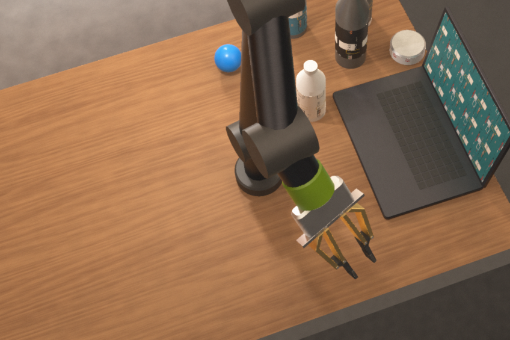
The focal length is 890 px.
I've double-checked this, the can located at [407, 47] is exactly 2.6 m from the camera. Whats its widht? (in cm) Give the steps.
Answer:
Distance from the camera ≈ 260.0 cm (from the question)
Endpoints: (390, 47), (425, 47)
Size in pixels = 425 - 390 = 35 px
Actual size = distance from the camera × size in pixels / focal length = 260.0 × 35 / 890 = 10.2 cm
